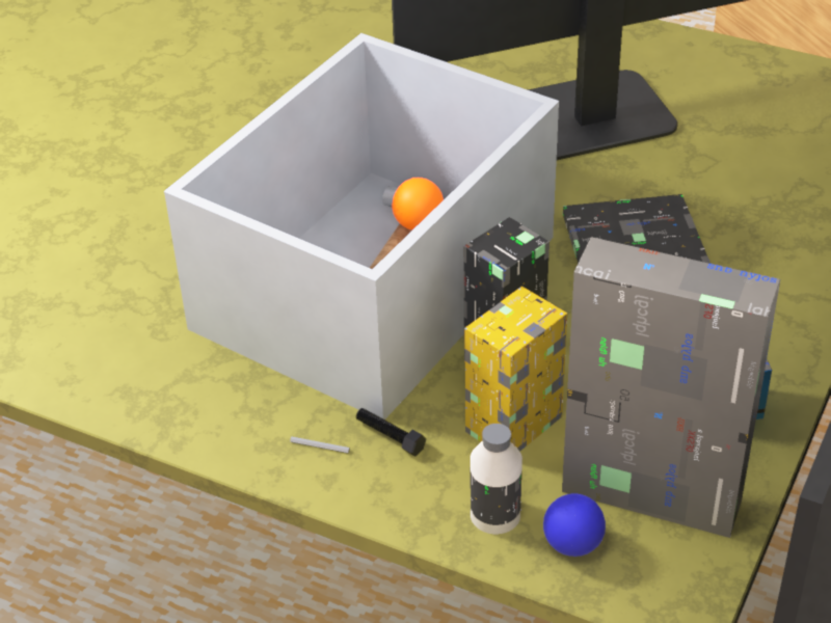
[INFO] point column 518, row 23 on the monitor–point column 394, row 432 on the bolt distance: 65 cm
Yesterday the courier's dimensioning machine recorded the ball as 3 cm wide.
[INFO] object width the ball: 3 cm
